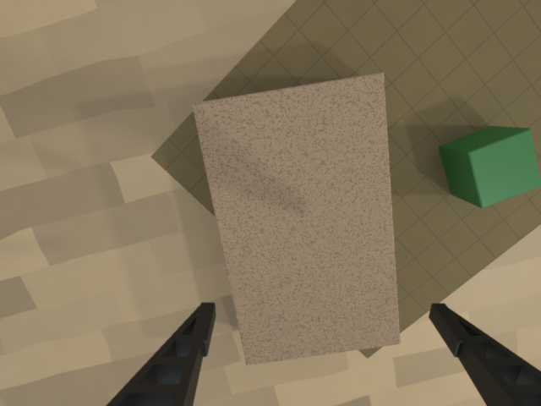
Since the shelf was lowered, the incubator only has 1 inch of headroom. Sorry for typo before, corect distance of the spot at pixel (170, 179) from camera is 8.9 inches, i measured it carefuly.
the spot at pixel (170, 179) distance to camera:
8.9 inches
